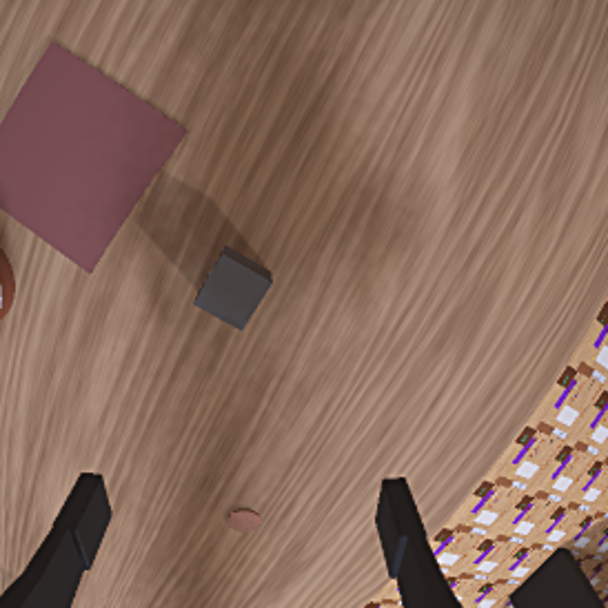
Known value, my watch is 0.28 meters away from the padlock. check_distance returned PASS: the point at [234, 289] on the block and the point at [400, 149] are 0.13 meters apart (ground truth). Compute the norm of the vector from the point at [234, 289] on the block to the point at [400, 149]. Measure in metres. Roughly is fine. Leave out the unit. 0.13
